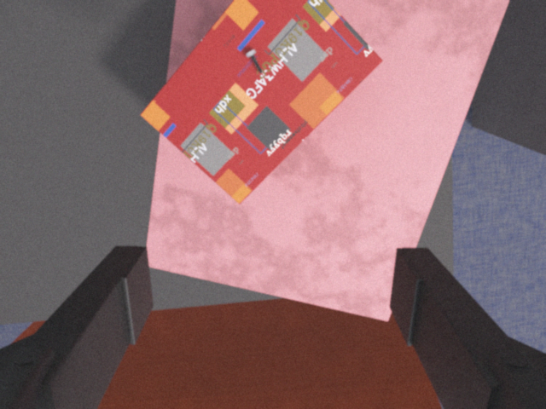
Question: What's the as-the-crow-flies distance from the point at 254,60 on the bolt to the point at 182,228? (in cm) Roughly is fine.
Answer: 22 cm.

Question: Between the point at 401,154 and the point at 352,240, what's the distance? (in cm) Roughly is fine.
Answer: 10 cm.

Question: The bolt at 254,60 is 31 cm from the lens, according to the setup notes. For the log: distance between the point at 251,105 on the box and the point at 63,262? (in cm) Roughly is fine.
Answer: 35 cm.

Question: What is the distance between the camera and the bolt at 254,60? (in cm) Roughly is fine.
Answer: 31 cm.

